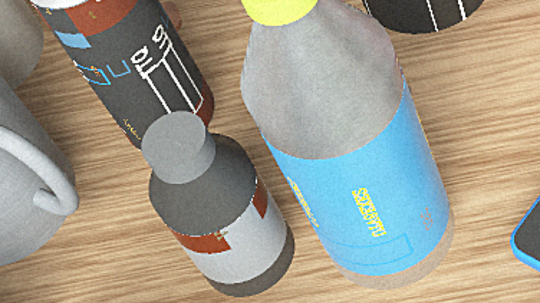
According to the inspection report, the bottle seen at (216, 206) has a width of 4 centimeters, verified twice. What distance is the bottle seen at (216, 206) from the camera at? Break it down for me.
True size ≈ 4.0 cm (as stated)
Edges: (171, 231), (257, 174)
Size in the image = √((257 − 171)² + (231 − 174)²) = 103 px
Focal length ≈ 1210 px
Distance = focal length × true size / size in the image = 1210 × 4.0 / 103 = 47.0 cm
